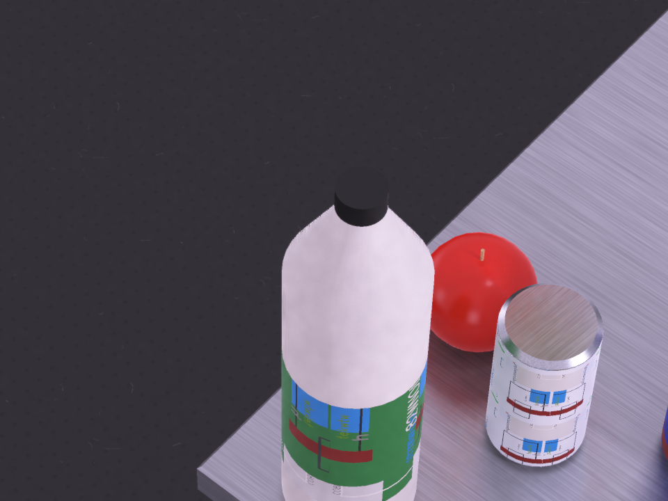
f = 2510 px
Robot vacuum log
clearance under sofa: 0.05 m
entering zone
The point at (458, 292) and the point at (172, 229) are 1.24 m apart.
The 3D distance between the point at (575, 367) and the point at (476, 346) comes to 0.13 m.
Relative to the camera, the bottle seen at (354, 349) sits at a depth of 1.43 m.
